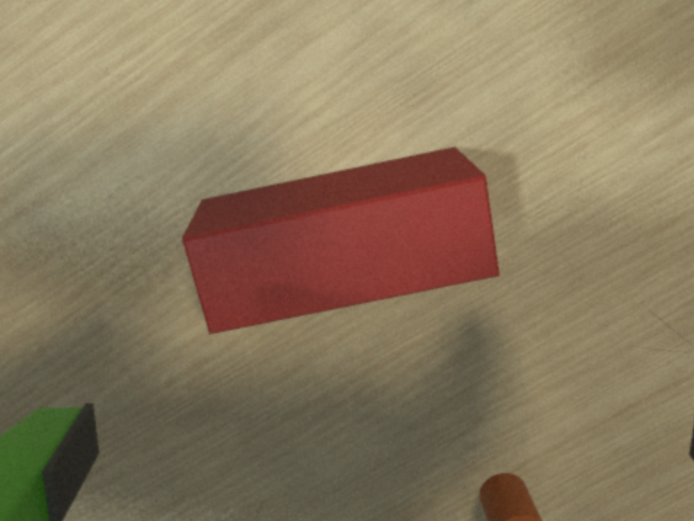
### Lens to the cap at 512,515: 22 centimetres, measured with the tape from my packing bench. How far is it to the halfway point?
11 centimetres

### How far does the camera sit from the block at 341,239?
16.6 centimetres

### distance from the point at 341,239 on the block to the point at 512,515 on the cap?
11.4 centimetres

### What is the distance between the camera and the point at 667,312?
22 centimetres

